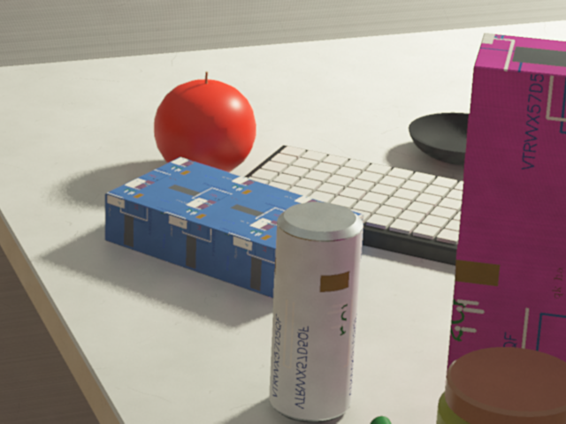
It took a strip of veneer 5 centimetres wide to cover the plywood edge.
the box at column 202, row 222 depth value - 140 centimetres.
